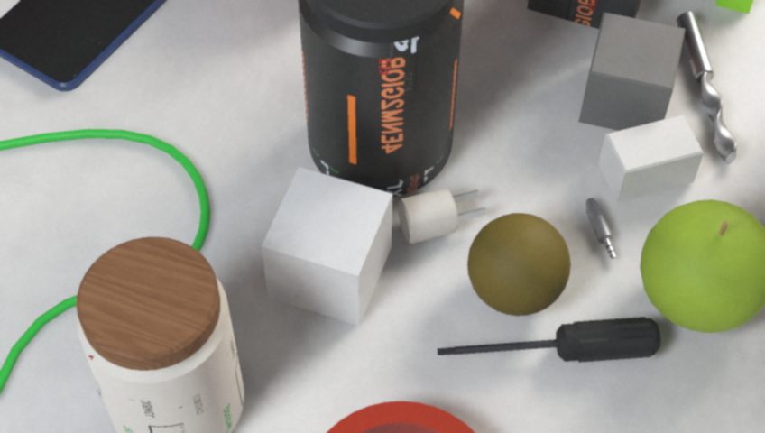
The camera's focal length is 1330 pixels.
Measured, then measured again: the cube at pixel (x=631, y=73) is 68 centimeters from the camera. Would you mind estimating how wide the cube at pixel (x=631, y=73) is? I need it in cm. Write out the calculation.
Distance from the camera = 68.0 cm (as stated)
Edge pixels: (590, 66), (673, 84)
Size in pixels = sqrt((673 - 590)^2 + (84 - 66)^2) = 85 px
Actual size = distance from the camera * size in pixels / focal length = 68.0 * 85 / 1330 = 4.3 cm
